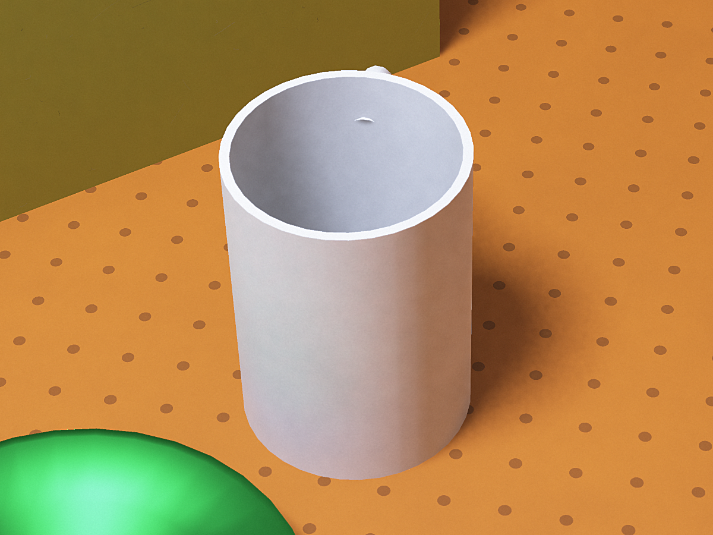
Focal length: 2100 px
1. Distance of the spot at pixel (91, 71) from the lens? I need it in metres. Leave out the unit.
0.73
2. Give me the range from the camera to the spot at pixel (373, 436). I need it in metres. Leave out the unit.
0.649
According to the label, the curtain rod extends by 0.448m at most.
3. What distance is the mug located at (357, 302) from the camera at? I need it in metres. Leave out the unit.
0.606
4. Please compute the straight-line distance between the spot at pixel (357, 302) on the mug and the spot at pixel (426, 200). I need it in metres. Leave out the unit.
0.068
